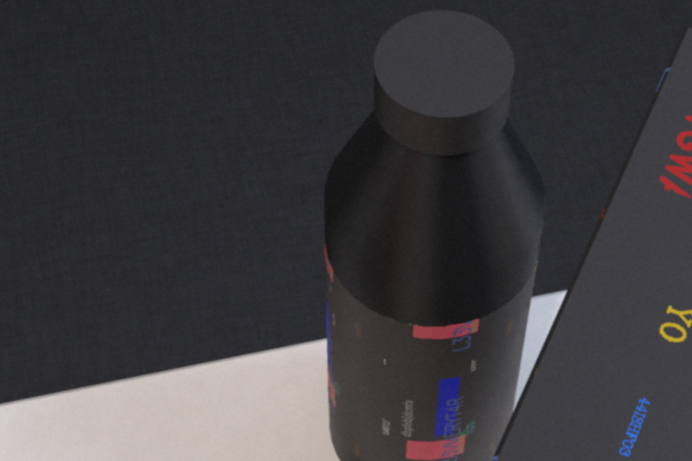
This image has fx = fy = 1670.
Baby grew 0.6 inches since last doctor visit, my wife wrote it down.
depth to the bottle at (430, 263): 14.8 inches
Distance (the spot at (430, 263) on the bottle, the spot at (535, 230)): 1.1 inches
